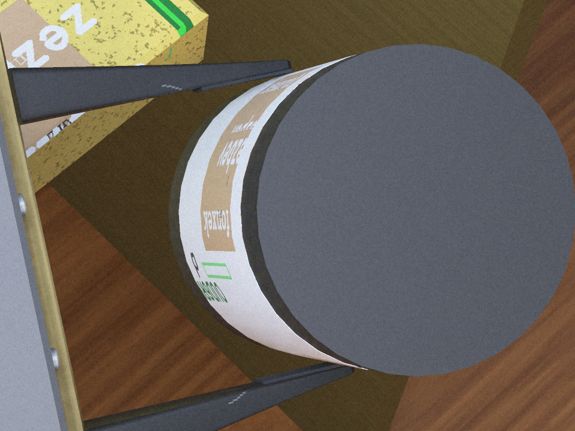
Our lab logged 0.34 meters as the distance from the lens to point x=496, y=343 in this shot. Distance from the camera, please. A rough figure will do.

0.34 meters

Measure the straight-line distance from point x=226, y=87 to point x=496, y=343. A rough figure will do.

0.51 meters

